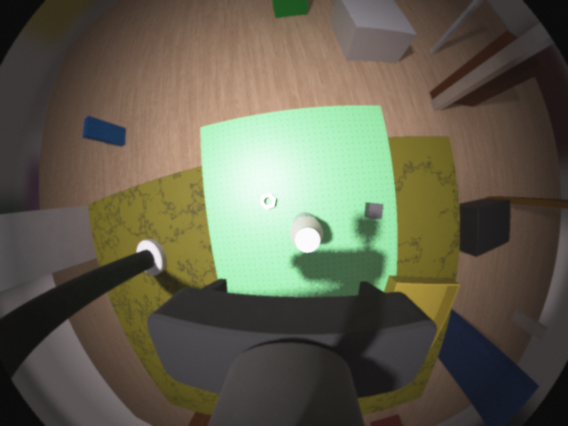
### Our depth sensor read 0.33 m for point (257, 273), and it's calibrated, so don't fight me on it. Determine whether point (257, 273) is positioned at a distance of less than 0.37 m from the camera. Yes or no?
yes

